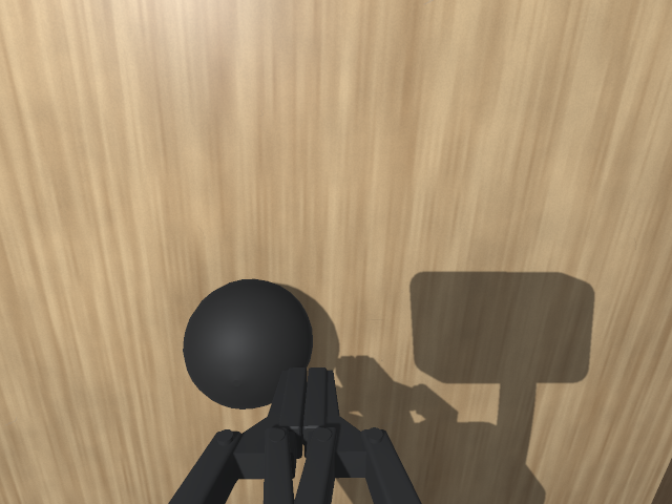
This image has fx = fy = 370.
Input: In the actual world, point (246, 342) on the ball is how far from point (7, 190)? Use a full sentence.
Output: From point (246, 342) on the ball to point (7, 190) it is 0.136 m.
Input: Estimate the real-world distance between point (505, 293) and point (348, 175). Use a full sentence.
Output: A string stretched from point (505, 293) to point (348, 175) would measure 0.105 m.
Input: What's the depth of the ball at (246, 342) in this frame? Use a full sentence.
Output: The camera sees the ball at (246, 342) at a depth of 0.139 m.
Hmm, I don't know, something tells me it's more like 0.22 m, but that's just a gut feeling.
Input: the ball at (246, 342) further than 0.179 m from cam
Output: no
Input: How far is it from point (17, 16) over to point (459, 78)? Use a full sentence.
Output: The vector from point (17, 16) to point (459, 78) has a length of 0.183 m.
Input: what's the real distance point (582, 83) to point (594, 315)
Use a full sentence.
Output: In the real scene, point (582, 83) and point (594, 315) are separated by 0.121 m, point to point.
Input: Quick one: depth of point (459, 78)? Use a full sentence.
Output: Relative to the camera, point (459, 78) sits at a depth of 0.159 m.
